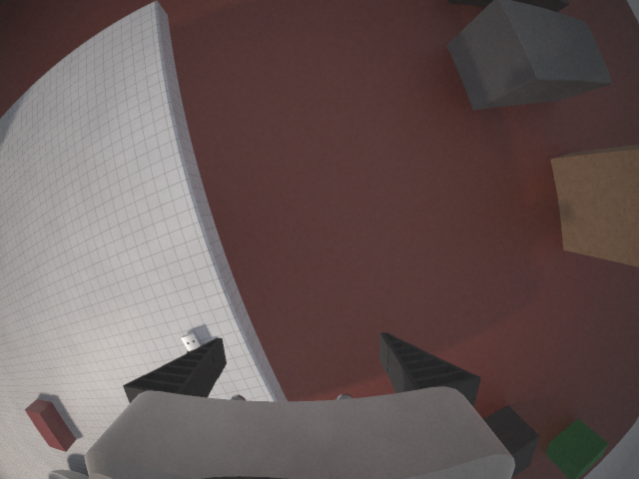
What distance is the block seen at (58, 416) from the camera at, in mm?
I'd estimate 181 mm.

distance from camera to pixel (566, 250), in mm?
It's 966 mm away.

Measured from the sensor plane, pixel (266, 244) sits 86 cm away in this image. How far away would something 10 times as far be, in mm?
That comes to 8600 mm.

